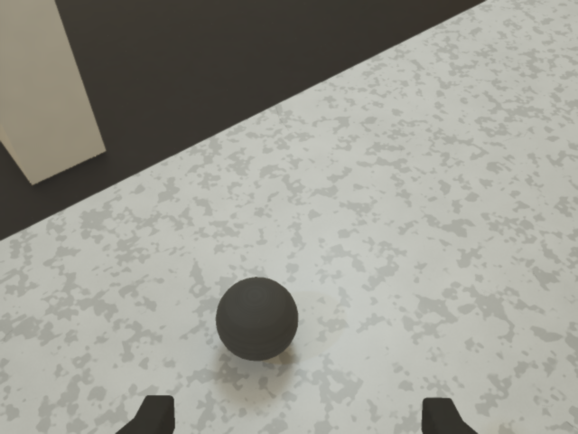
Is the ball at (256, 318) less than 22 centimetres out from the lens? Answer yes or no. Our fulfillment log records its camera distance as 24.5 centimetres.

no

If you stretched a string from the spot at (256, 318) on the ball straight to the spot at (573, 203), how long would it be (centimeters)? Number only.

21.8

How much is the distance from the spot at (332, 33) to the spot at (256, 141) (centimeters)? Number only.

191.8

